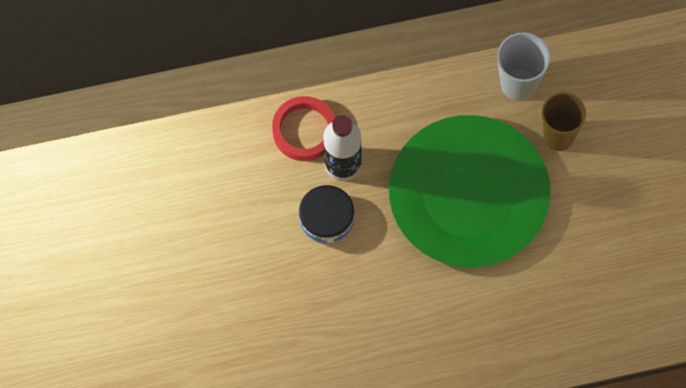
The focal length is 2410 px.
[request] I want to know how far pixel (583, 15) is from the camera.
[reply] approximately 455 centimetres
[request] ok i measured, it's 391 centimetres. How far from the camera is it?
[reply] 391 centimetres
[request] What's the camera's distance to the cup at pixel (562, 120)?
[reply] approximately 321 centimetres
